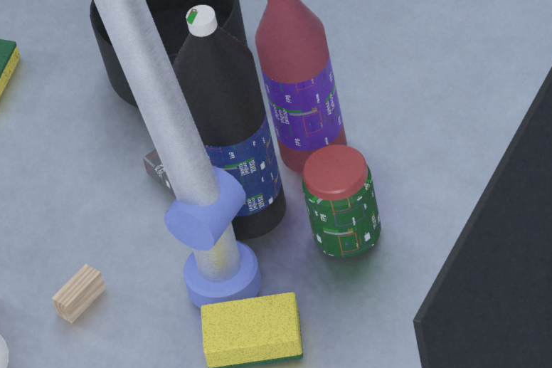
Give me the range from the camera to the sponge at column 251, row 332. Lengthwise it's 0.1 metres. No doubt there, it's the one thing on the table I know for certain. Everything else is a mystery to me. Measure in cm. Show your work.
Physical size = 10.0 cm (given)
Edge pixels: (202, 339), (299, 324)
Size in pixels = sqrt((299 - 202)^2 + (339 - 324)^2) = 98 px
Focal length ≈ 3260 px
Depth = focal length * physical size / size in pixels = 3260 * 10.0 / 98 = 332.7 cm
